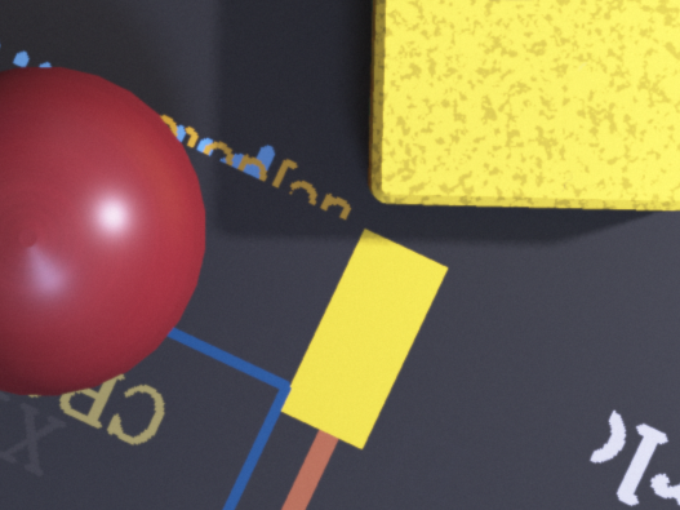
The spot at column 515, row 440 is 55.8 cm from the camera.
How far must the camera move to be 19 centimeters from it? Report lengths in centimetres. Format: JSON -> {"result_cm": 36.8}
